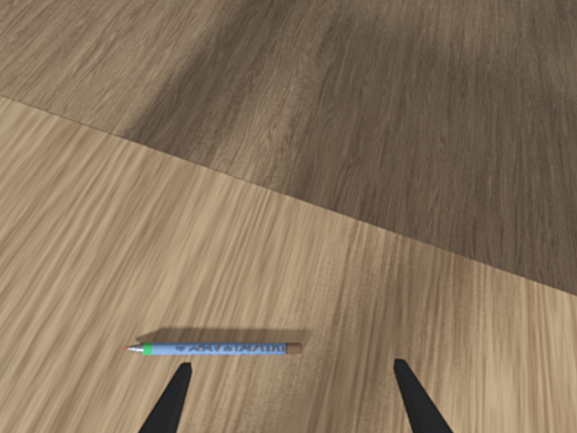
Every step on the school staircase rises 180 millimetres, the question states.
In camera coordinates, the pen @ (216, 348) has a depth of 271 millimetres.
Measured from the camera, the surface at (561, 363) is 328 millimetres away.
